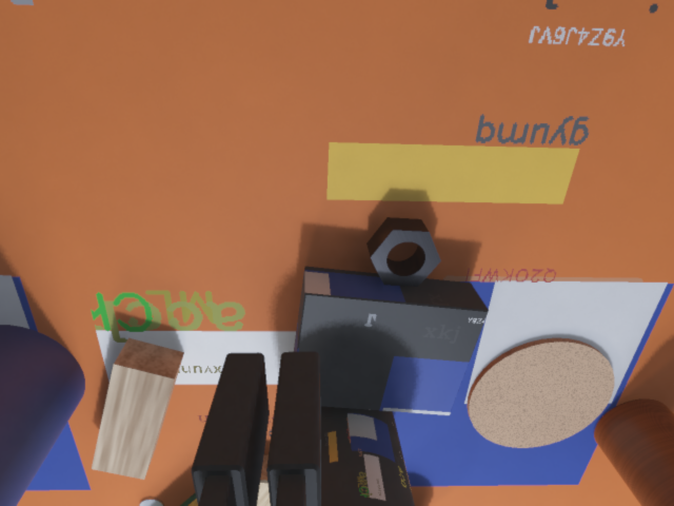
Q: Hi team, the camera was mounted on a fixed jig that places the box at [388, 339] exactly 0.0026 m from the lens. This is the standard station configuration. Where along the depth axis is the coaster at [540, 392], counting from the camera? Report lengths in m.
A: ~0.29 m
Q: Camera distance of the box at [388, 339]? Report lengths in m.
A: Roughly 0.23 m. The 0.0026 m figure must have the wrong number or unit.
